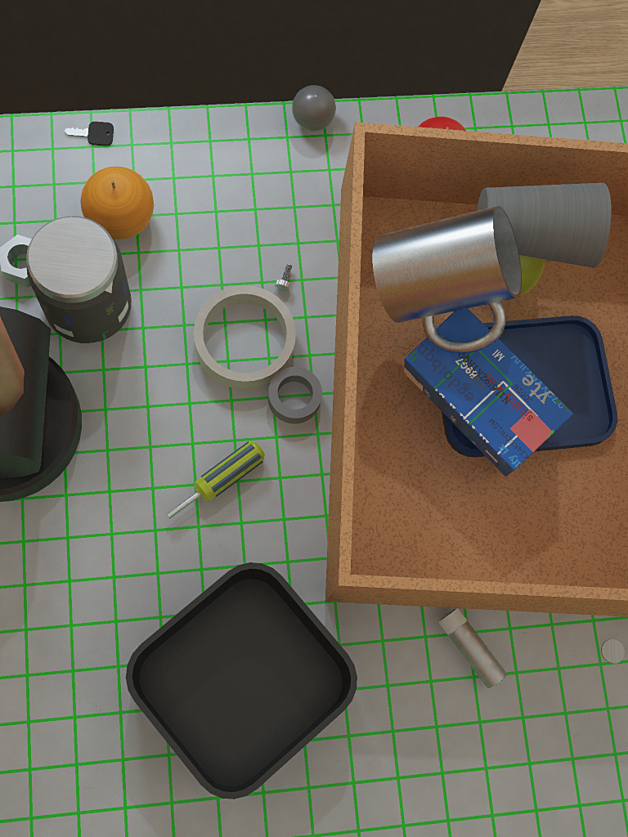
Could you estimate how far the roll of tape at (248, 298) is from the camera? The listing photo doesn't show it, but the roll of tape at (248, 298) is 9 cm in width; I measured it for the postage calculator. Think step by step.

Physical size = 9.0 cm (as stated)
Endpoints: (194, 337), (294, 337)
Size in pixels = 294 - 194 = 100 px
Focal length ≈ 1070 px
Depth = focal length * physical size / size in pixels = 1070 * 9.0 / 100 = 96.3 cm
